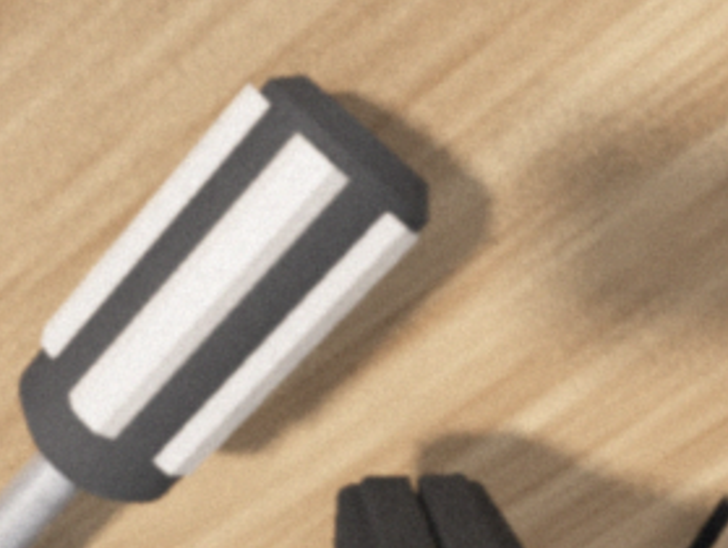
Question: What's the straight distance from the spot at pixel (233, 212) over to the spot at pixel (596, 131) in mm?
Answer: about 55 millimetres

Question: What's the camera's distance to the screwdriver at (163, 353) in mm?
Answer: about 79 millimetres

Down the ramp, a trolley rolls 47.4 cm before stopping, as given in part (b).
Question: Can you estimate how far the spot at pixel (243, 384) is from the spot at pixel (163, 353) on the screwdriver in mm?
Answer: about 10 millimetres

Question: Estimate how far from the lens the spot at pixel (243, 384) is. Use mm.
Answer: about 83 millimetres

